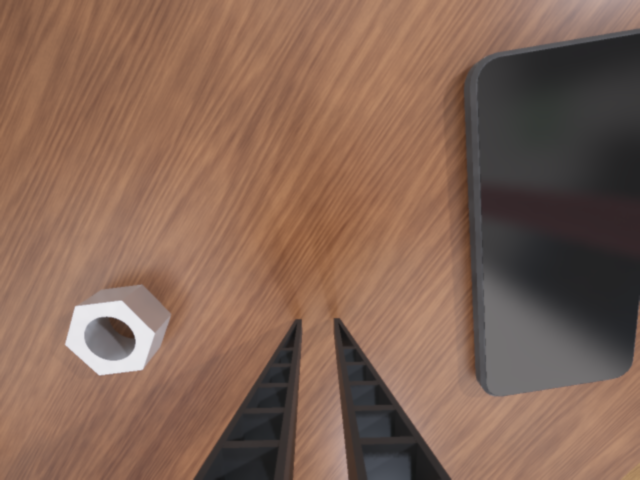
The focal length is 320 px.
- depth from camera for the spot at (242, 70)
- The distance between the lens and the spot at (242, 70) is 4.9 in.
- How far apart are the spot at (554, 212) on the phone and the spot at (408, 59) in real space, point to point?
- The Euclidean distance from the spot at (554, 212) on the phone to the spot at (408, 59) measures 3.4 in.
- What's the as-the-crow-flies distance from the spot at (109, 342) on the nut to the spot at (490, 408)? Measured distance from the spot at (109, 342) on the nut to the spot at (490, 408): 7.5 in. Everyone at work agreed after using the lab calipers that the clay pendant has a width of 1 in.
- In the real scene, the spot at (109, 342) on the nut and the spot at (490, 408) are separated by 7.5 in, point to point.
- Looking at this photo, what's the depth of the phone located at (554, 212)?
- The phone located at (554, 212) sits 5.3 in from the camera.
